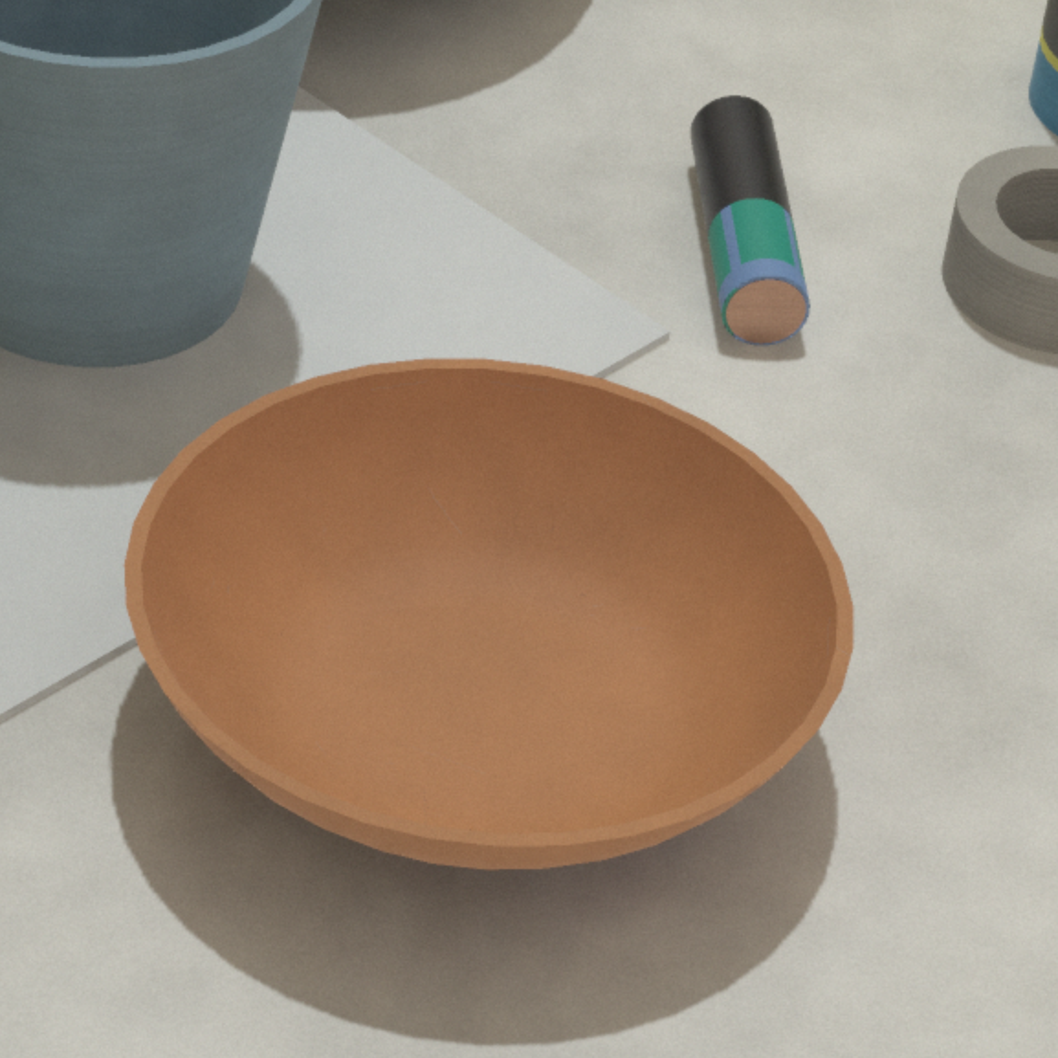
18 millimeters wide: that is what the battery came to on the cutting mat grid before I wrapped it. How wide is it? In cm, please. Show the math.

Real span ≈ 1.8 cm (your figure)
Answer: 1.8 cm
